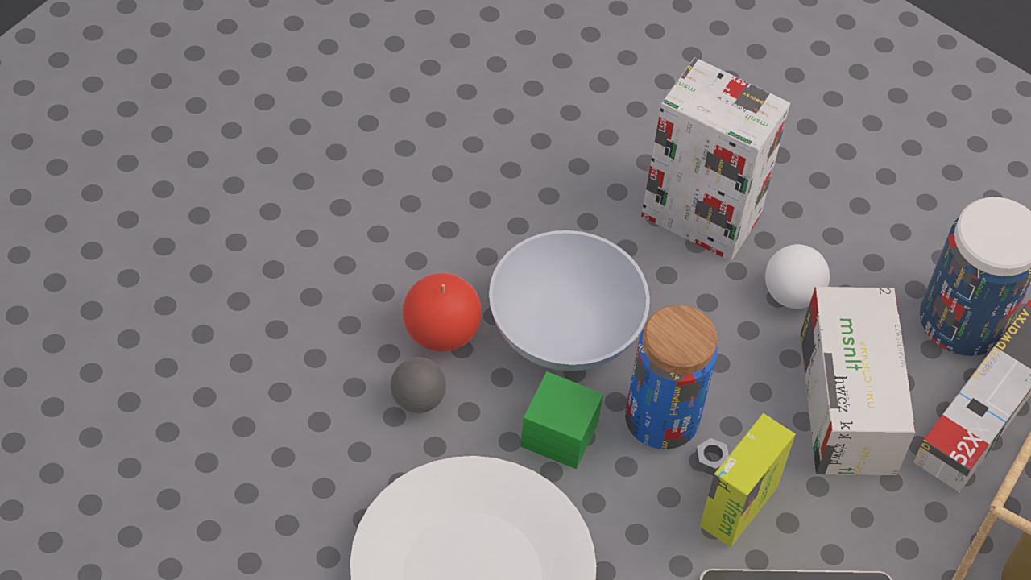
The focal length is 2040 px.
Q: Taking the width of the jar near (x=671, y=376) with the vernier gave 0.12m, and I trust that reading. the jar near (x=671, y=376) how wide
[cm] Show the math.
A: Actual size = 12.0 cm (given)
There's nothing to calculate: the width is 12.0 cm.
